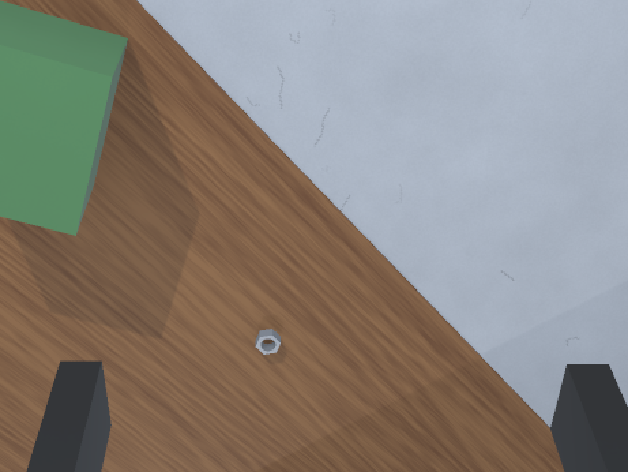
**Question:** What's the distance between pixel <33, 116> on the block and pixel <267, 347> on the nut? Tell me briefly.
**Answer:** Roughly 15.2 cm.

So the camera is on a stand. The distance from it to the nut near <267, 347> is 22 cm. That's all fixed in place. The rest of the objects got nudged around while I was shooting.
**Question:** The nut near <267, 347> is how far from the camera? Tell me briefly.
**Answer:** I'll go with the given 22 cm.

